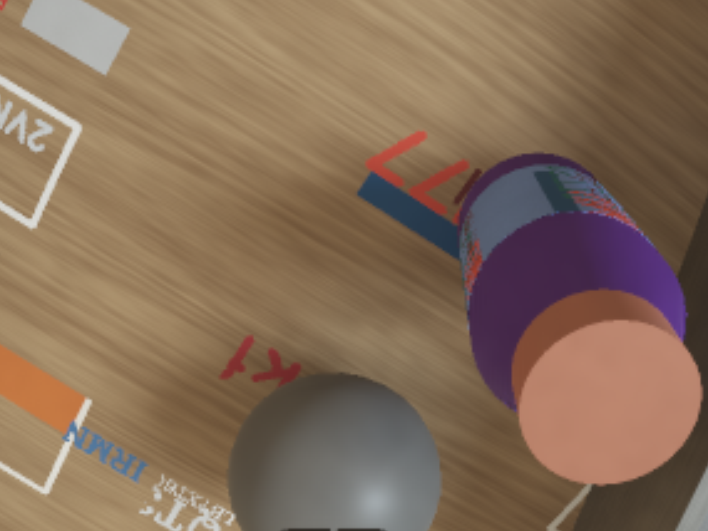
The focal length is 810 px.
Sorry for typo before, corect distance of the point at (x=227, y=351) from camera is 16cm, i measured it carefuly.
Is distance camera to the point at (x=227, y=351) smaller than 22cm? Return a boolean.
True

